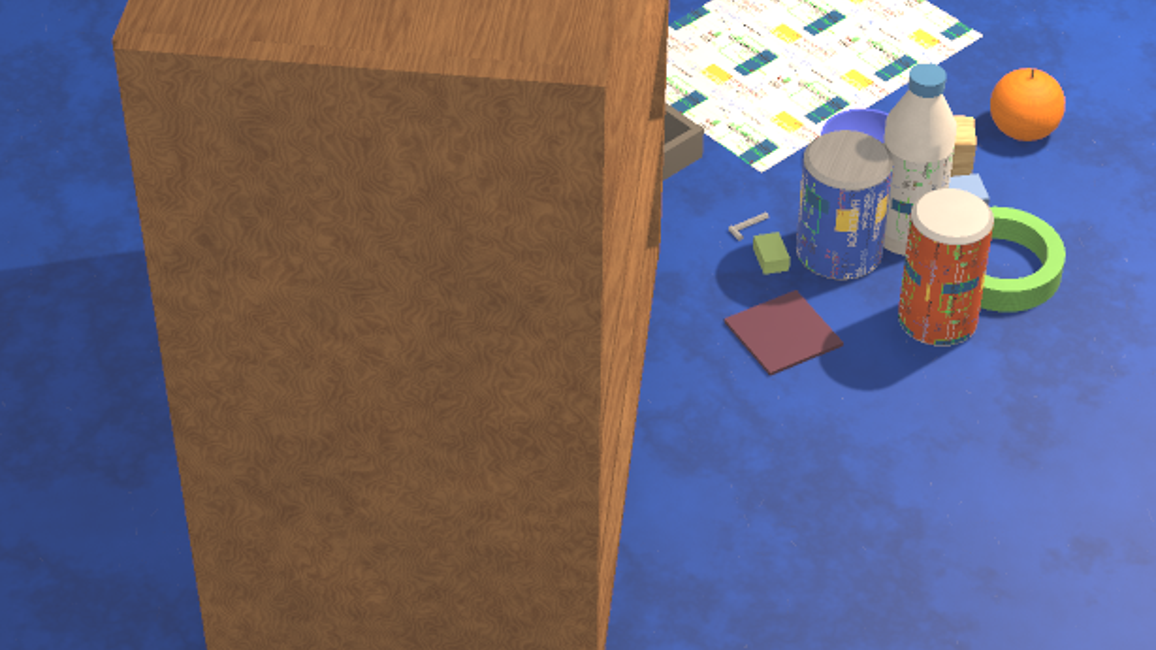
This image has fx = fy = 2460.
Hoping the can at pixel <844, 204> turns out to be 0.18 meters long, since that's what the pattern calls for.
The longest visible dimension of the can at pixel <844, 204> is 0.13 meters.
